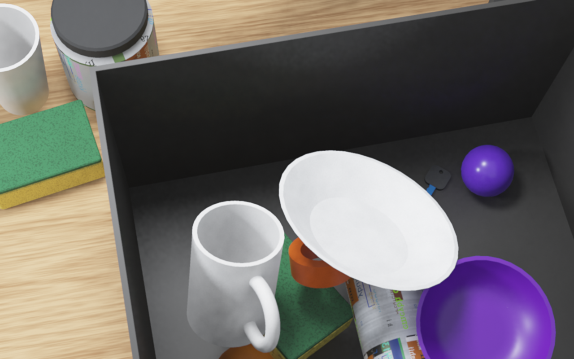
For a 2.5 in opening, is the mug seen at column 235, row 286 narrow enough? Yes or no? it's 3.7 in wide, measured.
No
